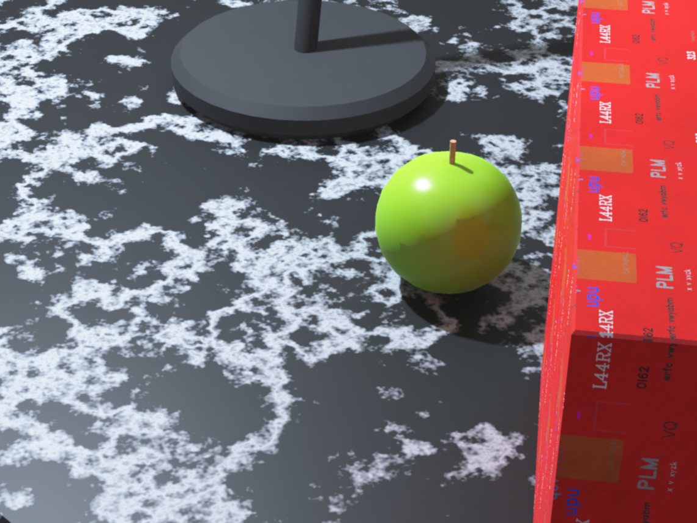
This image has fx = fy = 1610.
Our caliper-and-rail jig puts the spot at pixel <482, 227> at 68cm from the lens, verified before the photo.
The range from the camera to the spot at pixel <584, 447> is 40cm.
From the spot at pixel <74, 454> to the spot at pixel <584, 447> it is 27.5cm.
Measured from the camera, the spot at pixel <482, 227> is 68cm away.
